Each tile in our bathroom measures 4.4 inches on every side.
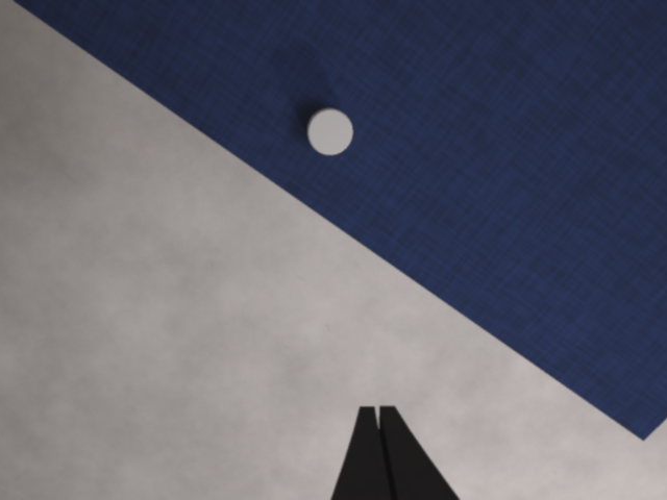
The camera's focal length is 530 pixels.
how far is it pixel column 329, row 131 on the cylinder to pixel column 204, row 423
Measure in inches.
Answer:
8.8
